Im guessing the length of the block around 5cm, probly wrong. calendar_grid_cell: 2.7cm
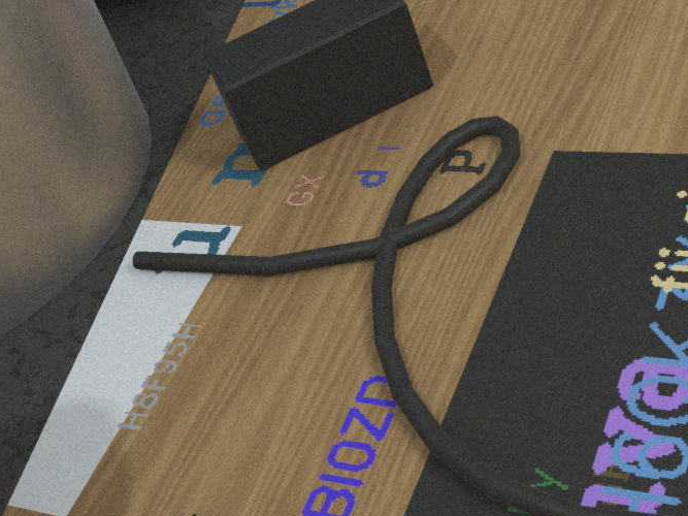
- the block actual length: 6.1cm
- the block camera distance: 38.5cm
